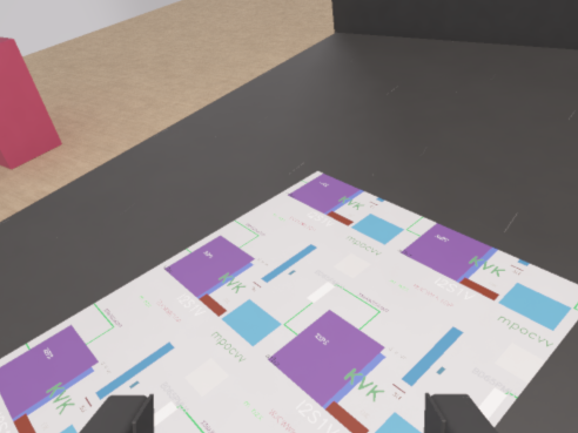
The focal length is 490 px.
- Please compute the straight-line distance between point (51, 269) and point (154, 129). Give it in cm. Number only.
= 249.7
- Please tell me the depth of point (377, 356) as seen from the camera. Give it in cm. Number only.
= 23.8
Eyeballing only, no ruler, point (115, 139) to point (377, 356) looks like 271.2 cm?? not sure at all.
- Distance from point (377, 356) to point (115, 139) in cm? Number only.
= 267.1
